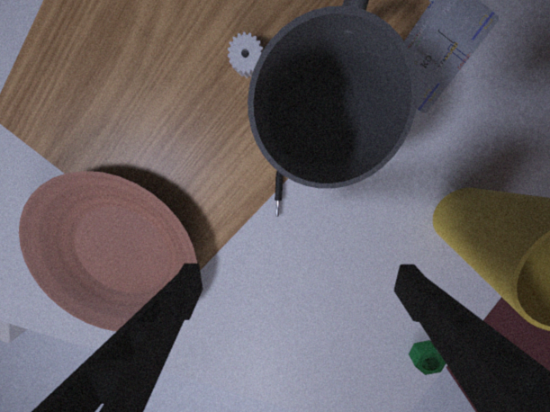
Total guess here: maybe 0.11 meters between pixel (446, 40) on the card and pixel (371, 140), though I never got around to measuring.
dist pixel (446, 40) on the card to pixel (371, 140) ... 0.124 meters.
